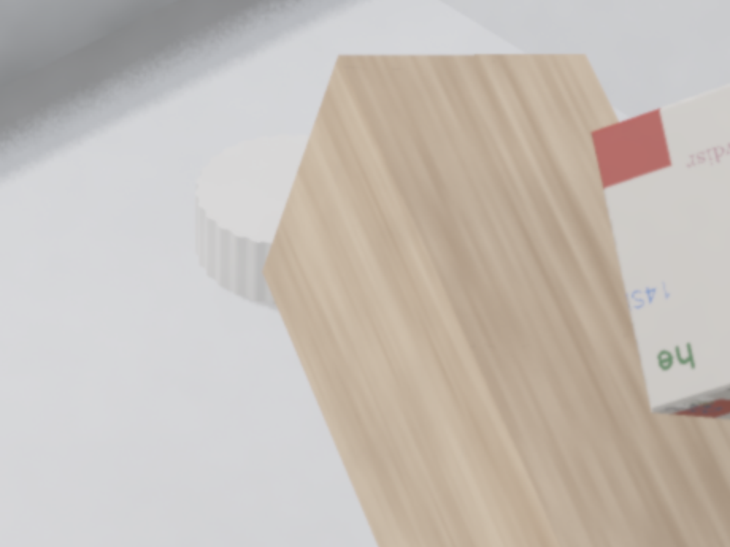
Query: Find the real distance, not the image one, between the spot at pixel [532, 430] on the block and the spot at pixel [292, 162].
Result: Approx. 12.8 inches
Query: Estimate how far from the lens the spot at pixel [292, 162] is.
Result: Approx. 58.1 inches
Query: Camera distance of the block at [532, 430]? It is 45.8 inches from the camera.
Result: 45.8 inches
